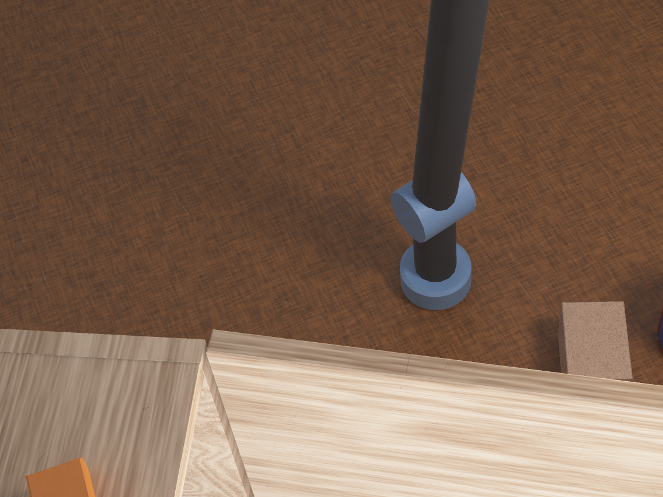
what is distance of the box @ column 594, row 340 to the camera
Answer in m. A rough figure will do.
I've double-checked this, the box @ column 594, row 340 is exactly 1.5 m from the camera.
1.5 m
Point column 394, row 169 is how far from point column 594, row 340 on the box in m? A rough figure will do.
0.4 m
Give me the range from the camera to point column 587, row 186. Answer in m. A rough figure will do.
1.7 m
